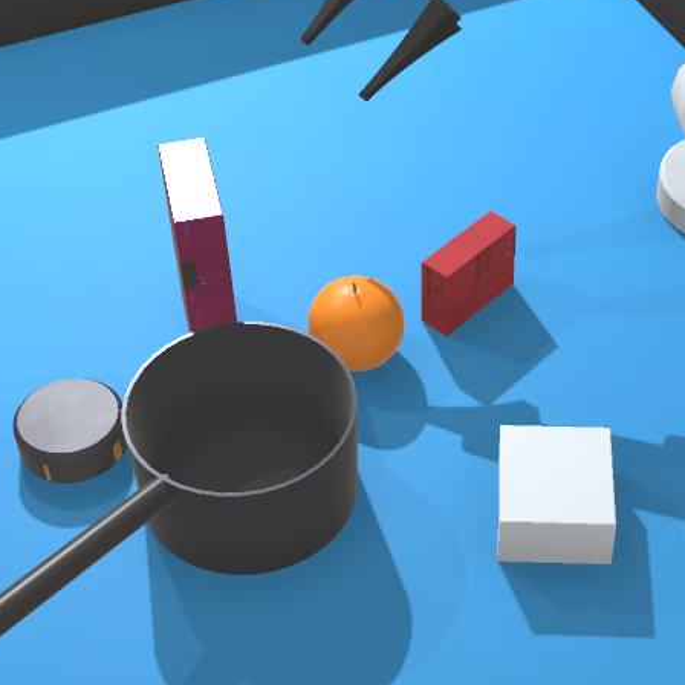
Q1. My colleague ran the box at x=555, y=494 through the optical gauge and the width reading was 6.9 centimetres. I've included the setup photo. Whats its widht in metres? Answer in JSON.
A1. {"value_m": 0.069}

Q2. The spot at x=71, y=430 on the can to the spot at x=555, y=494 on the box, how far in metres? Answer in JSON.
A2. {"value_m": 0.309}

